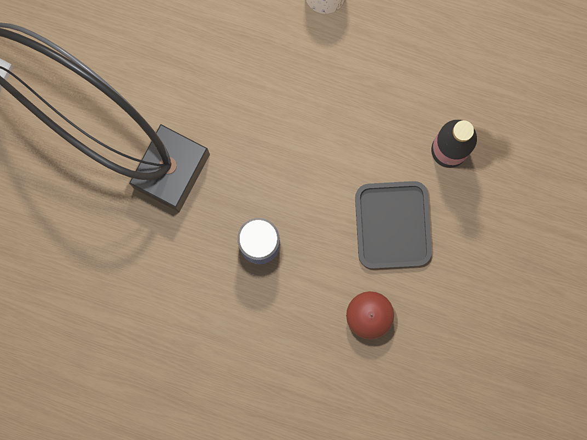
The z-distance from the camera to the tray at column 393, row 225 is 2.76m.
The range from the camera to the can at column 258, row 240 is 2.64m.
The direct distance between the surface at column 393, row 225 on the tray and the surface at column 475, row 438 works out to 0.37m.
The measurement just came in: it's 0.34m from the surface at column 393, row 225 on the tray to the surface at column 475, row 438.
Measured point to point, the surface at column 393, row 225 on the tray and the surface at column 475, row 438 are 0.34m apart.
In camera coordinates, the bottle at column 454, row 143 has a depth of 2.39m.
